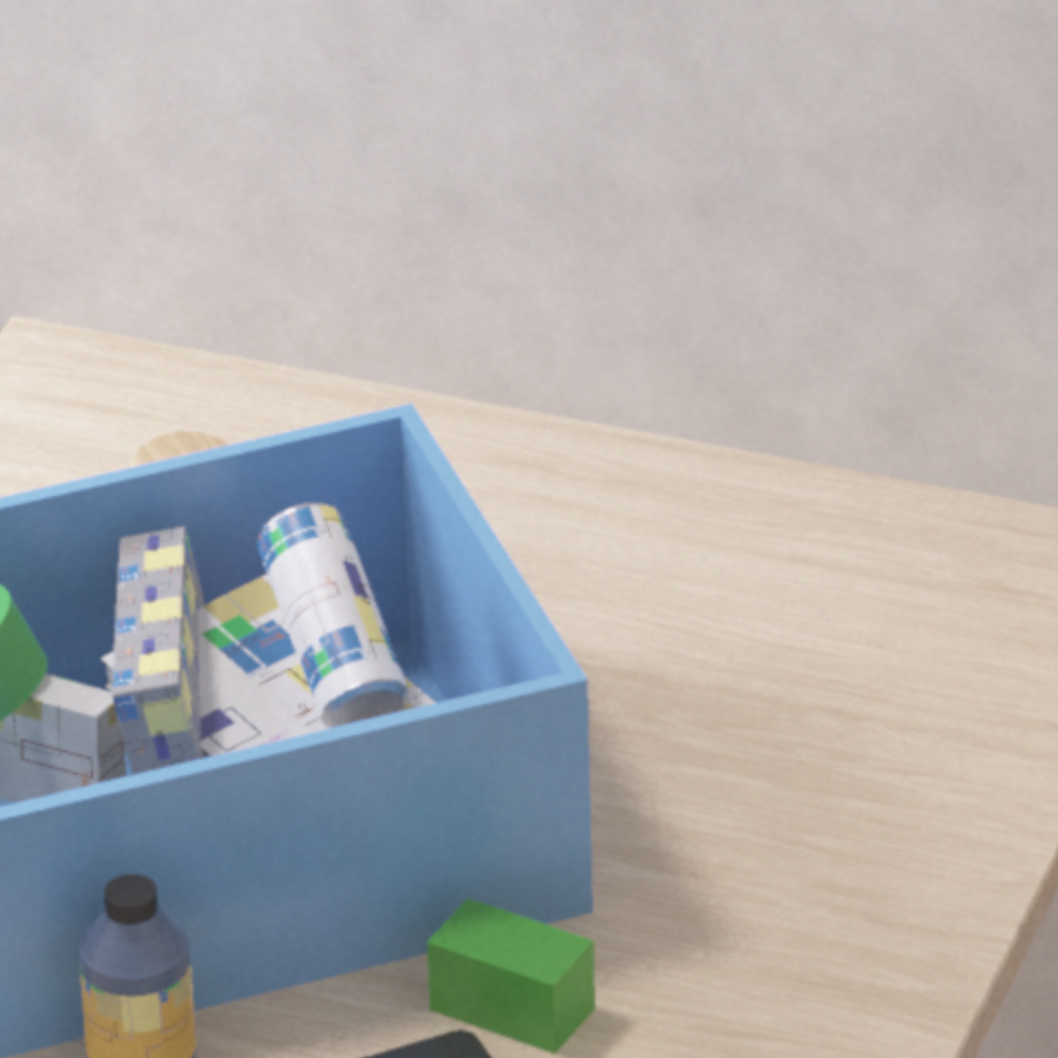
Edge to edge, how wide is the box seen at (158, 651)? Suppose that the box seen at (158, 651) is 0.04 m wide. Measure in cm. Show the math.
True size = 4.0 cm (your figure)
So the width is 4.0 cm.
